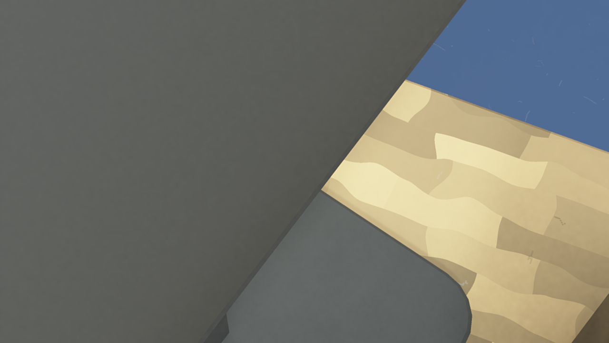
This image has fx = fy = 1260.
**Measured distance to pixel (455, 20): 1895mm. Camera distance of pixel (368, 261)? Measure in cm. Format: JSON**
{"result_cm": 80.7}

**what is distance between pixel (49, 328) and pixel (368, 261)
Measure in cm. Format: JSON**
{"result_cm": 37.6}

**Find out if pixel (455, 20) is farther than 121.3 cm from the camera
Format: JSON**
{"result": true}

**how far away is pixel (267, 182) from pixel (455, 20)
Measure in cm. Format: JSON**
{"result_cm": 133.6}

